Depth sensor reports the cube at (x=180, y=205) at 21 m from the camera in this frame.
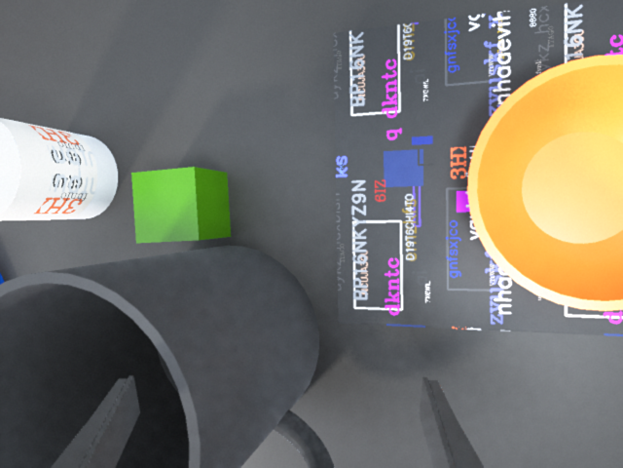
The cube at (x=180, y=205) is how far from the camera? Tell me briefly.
Roughly 20.9 centimetres. The 21 m figure must have the wrong number or unit.
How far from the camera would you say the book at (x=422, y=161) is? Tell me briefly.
Roughly 19.9 centimetres from the viewpoint.
